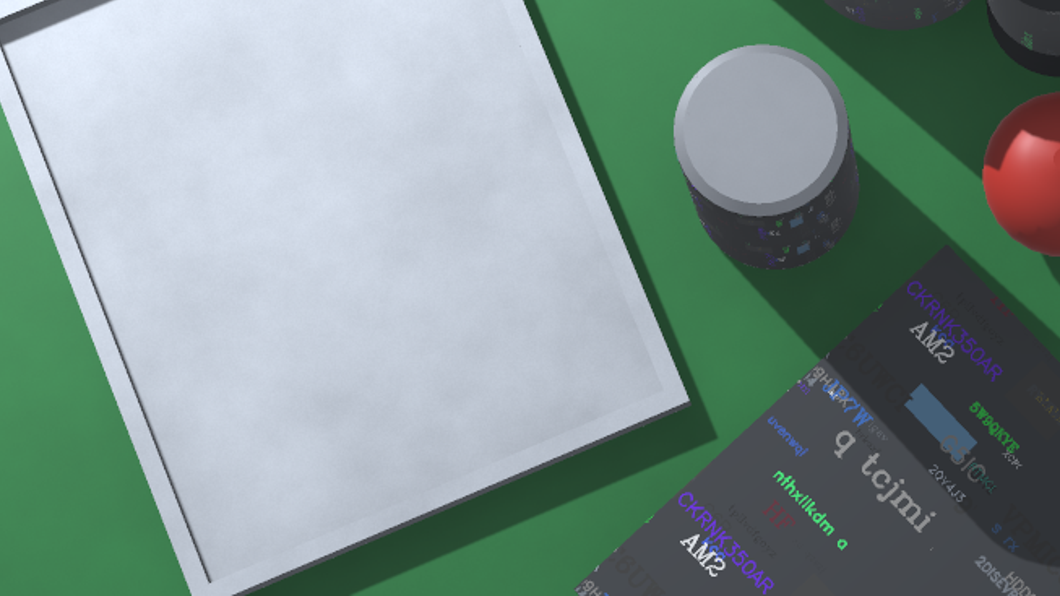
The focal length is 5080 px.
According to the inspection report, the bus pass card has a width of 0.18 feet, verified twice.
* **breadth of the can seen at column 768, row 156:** 0.2 feet
